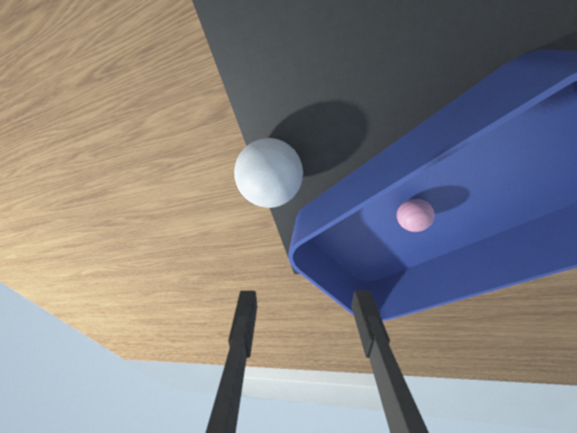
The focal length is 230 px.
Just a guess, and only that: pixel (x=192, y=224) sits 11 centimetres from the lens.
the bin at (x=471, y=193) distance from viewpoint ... 23.8 centimetres
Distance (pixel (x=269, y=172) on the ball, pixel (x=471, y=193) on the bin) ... 21.1 centimetres
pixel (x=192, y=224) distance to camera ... 33.8 centimetres
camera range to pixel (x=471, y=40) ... 17 centimetres
